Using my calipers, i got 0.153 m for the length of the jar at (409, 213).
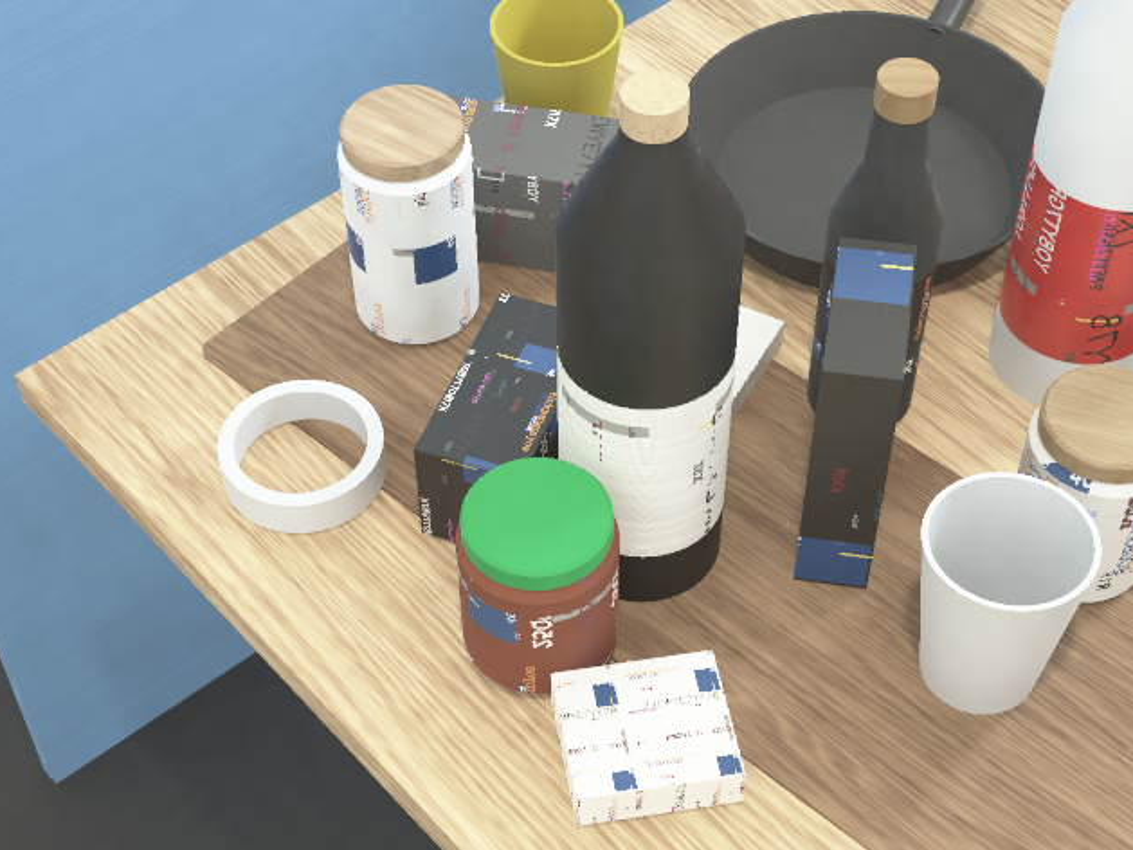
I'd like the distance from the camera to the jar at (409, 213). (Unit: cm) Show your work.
Real size = 15.3 cm (as stated)
Endpoints: (400, 85), (415, 343)
Size in pixels = sqrt((415 - 400)**2 + (343 - 85)**2) = 258 px
Focal length ~ 2040 px
Distance from the camera = focal length * real size / size in pixels = 2040 * 15.3 / 258 = 121.0 cm
